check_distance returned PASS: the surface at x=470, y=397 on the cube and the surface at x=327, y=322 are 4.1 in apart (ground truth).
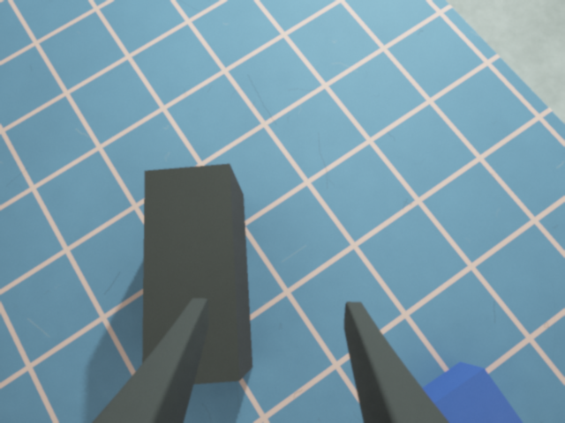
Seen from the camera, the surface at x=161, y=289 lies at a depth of 9.9 in.
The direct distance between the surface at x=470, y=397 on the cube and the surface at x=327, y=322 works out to 4.1 in.
